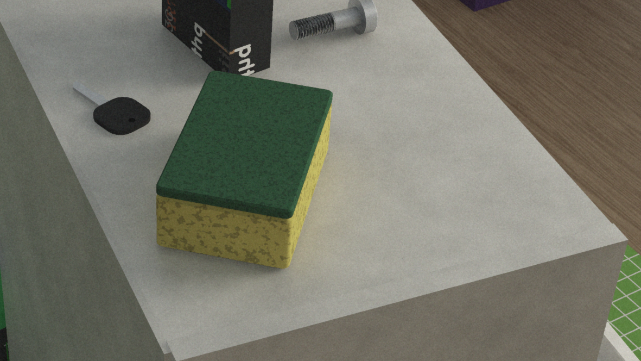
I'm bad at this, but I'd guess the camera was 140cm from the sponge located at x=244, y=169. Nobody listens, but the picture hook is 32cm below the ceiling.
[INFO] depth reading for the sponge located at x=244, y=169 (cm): 70.4
